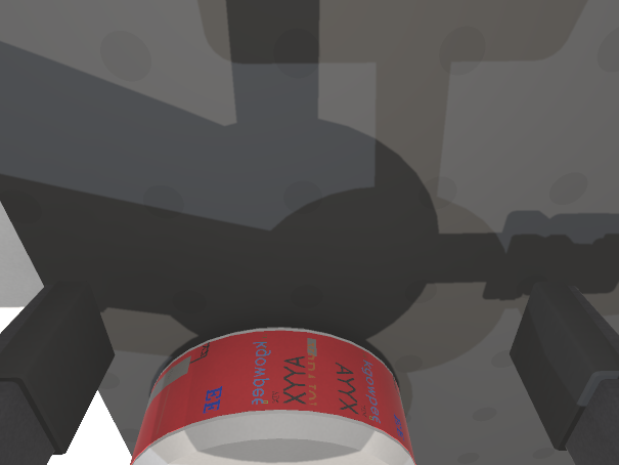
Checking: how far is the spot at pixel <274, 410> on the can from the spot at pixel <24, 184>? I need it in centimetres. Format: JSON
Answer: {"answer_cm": 7.9}
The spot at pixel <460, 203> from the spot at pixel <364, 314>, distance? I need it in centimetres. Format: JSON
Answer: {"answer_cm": 4.5}
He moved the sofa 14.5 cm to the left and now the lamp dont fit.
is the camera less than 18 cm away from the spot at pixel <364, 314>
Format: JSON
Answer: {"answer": true}
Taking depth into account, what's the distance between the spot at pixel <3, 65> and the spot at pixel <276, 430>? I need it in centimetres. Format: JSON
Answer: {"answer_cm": 9.7}
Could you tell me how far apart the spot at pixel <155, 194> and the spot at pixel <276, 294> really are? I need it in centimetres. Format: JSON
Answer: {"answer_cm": 4.3}
